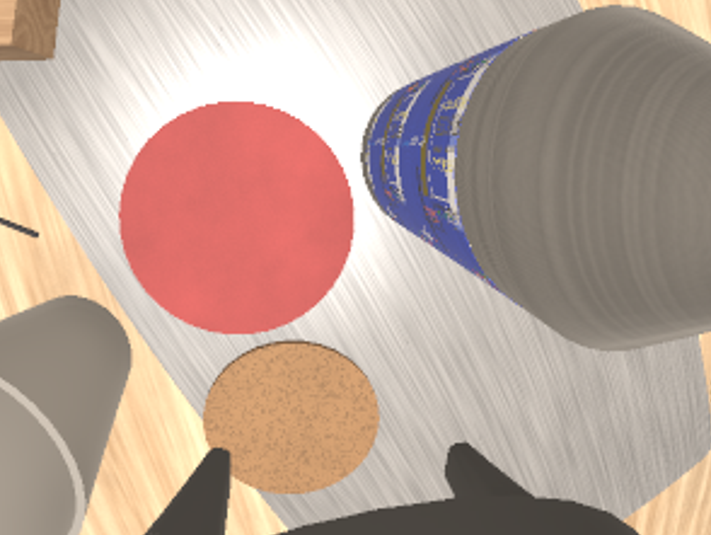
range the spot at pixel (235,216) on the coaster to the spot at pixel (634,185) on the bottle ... 6.9 in
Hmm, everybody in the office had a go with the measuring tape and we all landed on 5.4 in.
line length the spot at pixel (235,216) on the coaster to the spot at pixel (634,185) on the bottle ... 5.4 in
